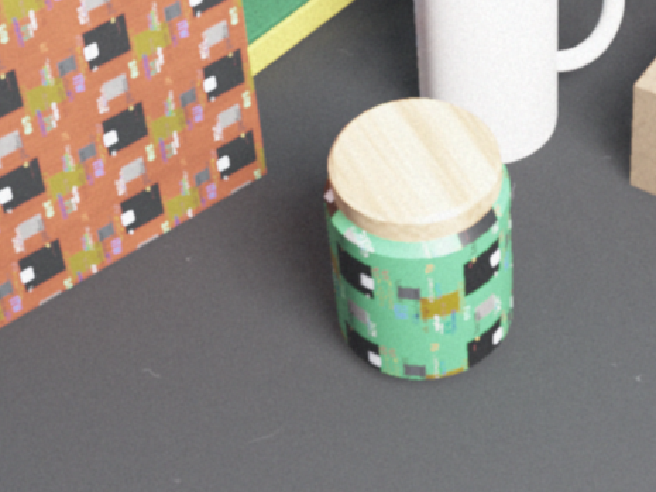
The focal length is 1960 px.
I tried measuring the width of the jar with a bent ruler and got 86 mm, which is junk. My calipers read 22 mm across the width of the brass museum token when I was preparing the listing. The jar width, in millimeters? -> Around 77 mm.
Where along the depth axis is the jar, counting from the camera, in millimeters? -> Around 808 mm.
